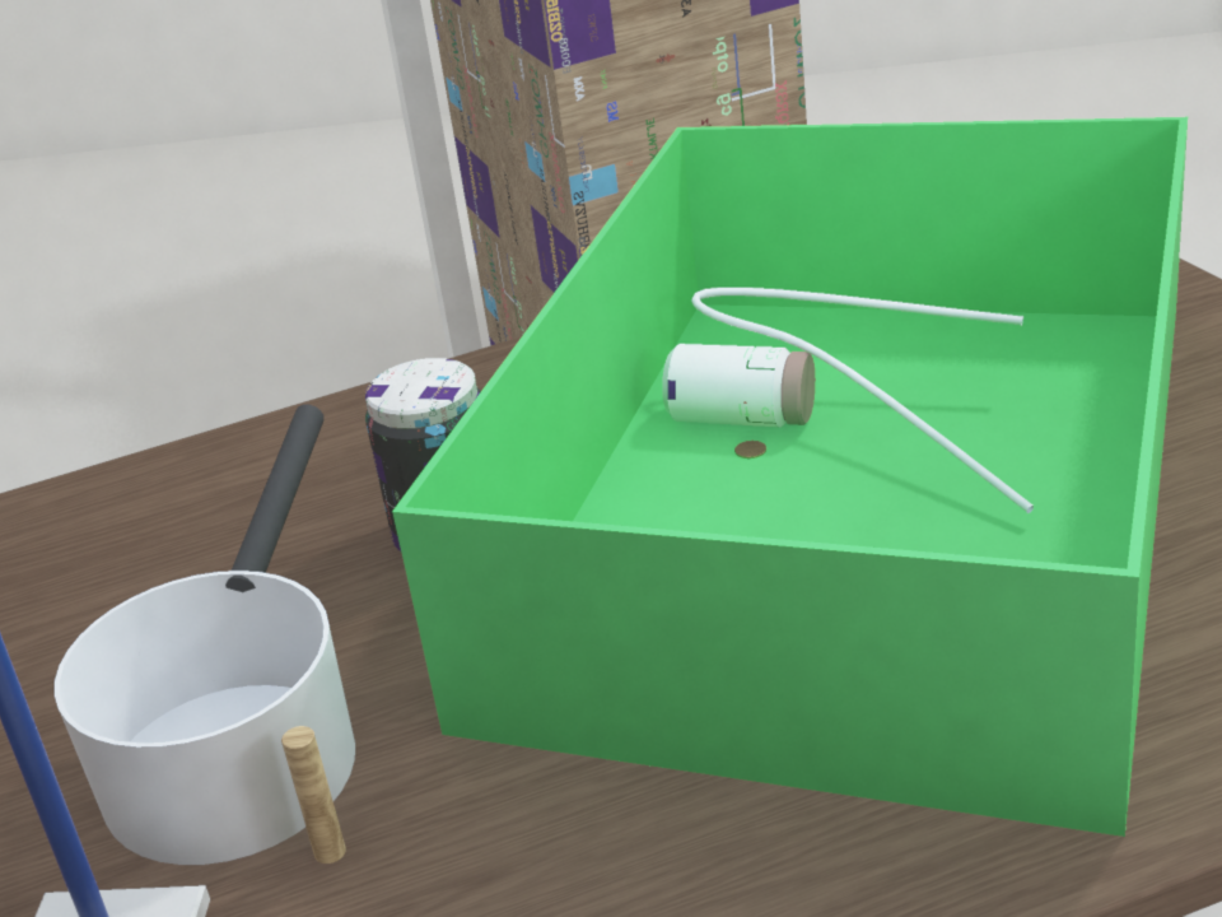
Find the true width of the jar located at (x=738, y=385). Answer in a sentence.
Edge to edge, the jar located at (x=738, y=385) spans 2.4 inches.
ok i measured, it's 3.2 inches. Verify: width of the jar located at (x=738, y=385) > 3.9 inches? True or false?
false
